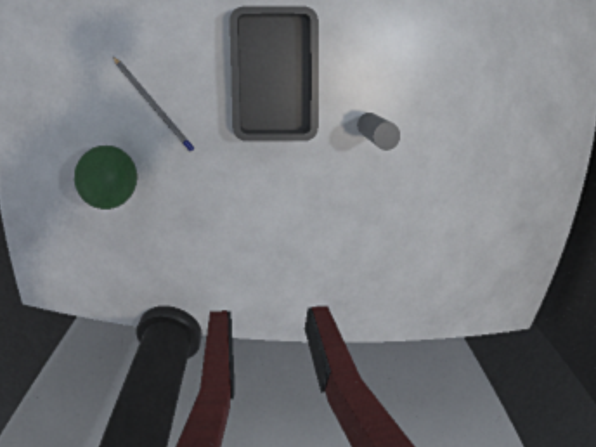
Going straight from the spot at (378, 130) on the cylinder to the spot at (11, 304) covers 1.8 metres.
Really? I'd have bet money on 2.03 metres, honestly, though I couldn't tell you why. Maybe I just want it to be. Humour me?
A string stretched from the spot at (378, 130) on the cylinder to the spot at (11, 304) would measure 1.8 metres.
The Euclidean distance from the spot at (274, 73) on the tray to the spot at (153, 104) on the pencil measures 0.13 metres.
